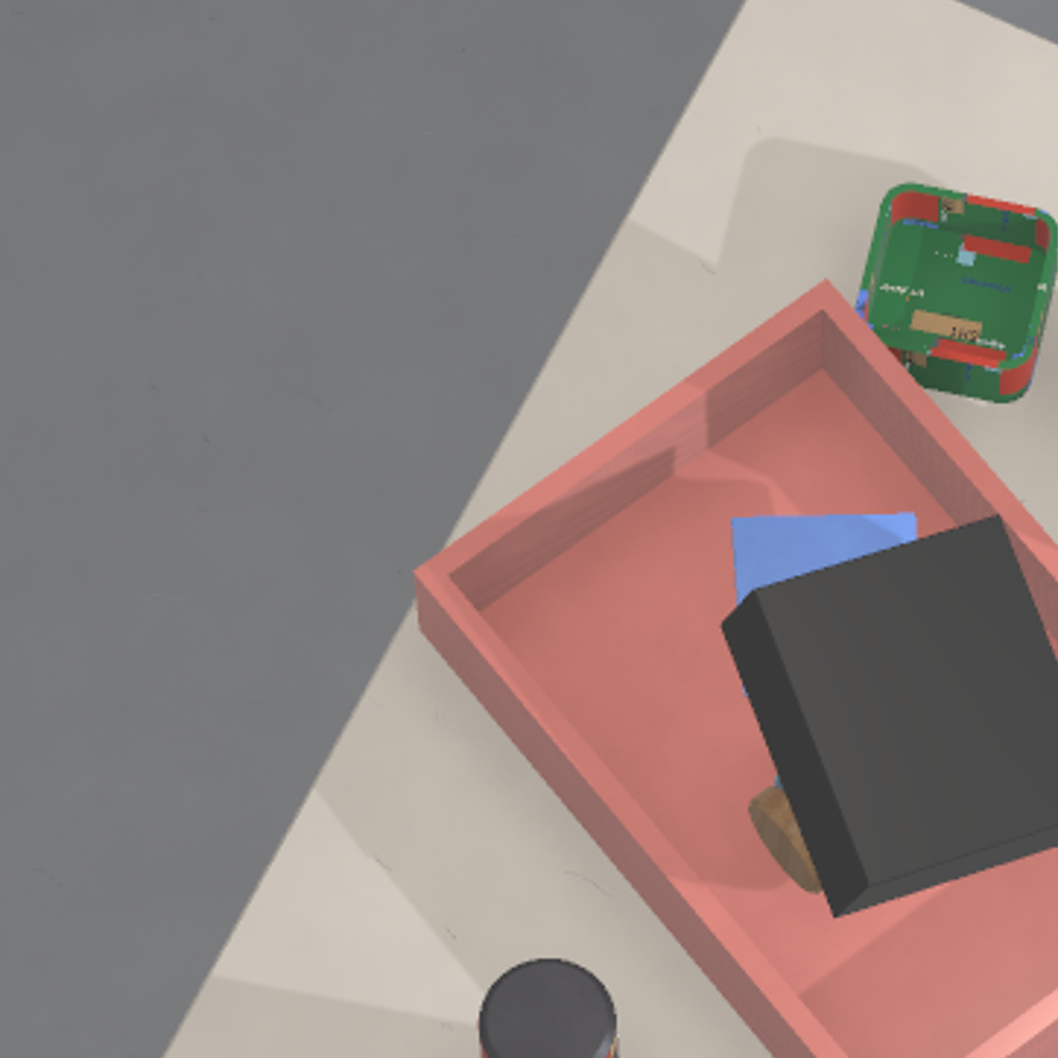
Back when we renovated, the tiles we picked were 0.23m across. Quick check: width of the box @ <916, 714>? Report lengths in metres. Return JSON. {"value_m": 0.15}
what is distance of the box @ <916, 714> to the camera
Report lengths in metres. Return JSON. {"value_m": 4}
